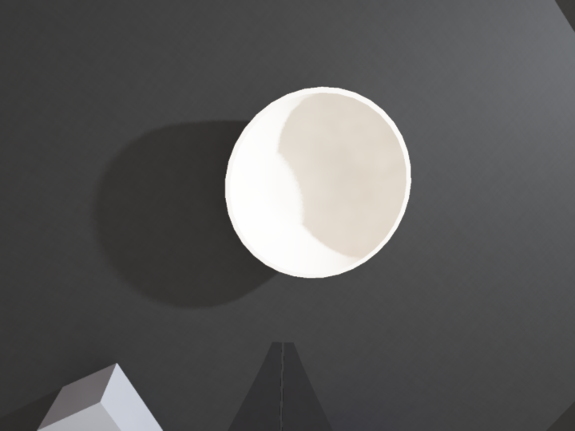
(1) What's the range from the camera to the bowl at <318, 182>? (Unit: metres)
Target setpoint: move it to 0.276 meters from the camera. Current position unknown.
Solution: 0.248 meters
